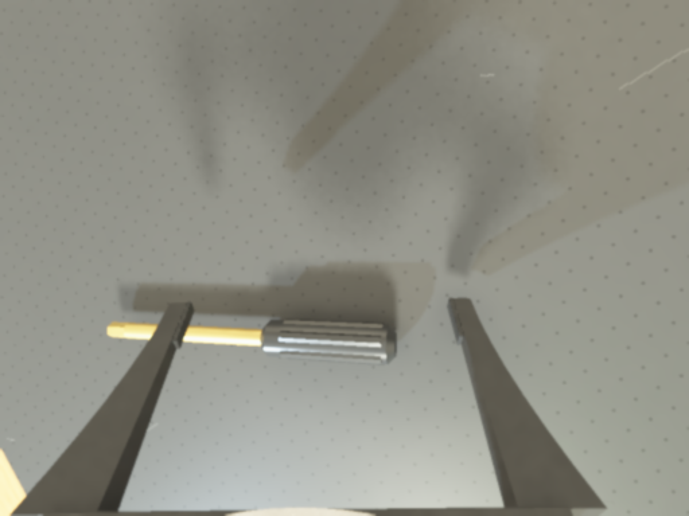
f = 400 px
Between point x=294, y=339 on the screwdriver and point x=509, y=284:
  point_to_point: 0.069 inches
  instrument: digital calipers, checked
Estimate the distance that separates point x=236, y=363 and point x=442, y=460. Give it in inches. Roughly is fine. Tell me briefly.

Close to 4 inches.

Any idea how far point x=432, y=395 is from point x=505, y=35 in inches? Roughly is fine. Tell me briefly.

6 inches or so.

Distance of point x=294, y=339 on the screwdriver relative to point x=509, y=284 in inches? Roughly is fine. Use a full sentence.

I think there's been a mix-up: it looks like 3 inches, not 0.069 inches.

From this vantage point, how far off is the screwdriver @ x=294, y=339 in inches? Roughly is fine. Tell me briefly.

That's 6 inches.

